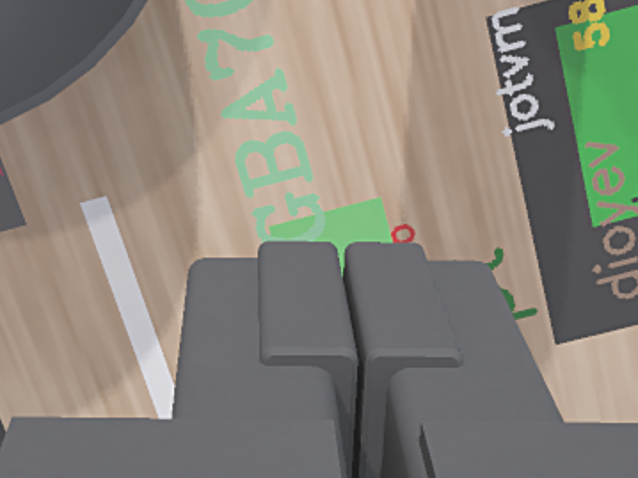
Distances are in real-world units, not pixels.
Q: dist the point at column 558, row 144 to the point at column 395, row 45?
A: 63 millimetres.
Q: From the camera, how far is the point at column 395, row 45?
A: 357 millimetres.
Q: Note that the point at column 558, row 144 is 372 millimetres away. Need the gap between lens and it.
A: 372 millimetres.
